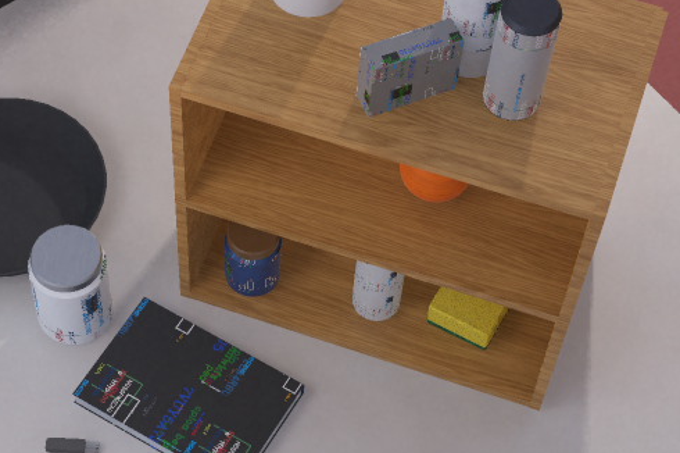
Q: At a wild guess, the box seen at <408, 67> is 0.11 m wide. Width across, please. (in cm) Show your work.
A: Distance ≈ 158.4 cm
Endpoints: (357, 84), (462, 49)
Apparent size = √((462 − 357)² + (84 − 49)²) = 111 px
Focal length ≈ 1760 px
Actual size = distance × apparent size / focal length = 158.4 × 111 / 1760 = 10.0 cm
